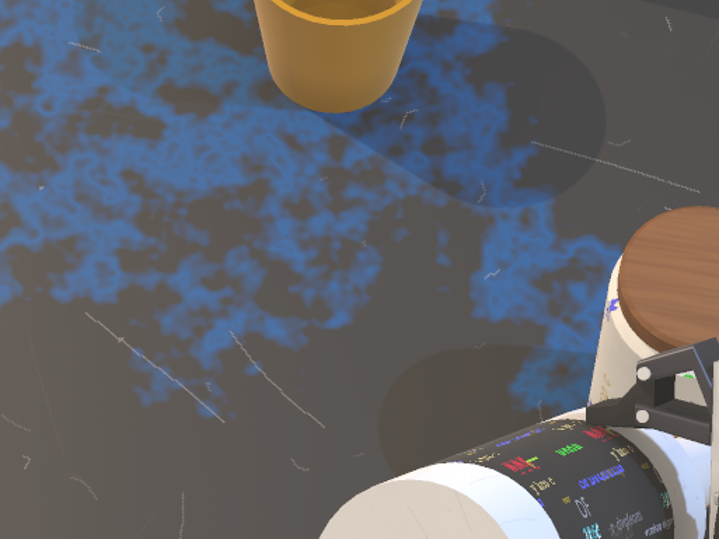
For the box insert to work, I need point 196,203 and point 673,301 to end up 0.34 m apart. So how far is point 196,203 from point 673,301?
0.28 m.
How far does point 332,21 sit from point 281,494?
0.21 m.
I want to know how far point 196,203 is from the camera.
2.12 m.
